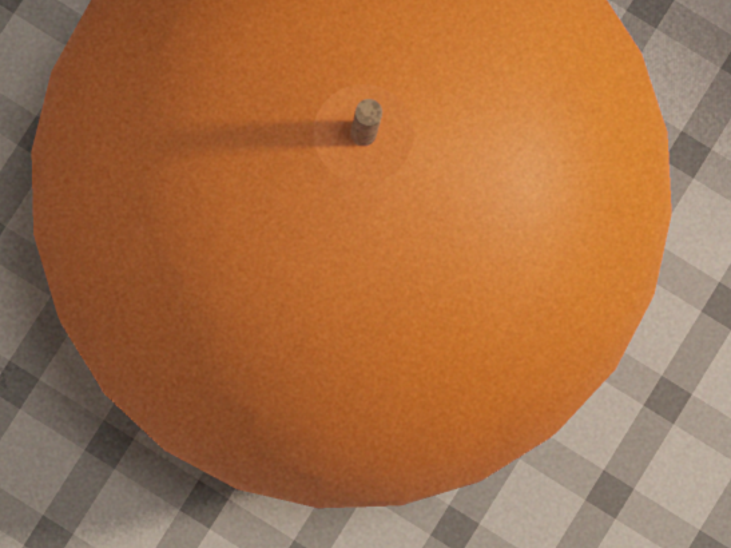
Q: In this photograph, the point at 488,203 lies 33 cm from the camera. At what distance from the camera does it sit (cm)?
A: 33 cm
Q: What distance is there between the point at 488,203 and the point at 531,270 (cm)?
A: 0.9 cm
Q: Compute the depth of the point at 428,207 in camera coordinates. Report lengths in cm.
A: 32.9 cm
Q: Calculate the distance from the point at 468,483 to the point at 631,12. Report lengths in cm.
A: 7.9 cm
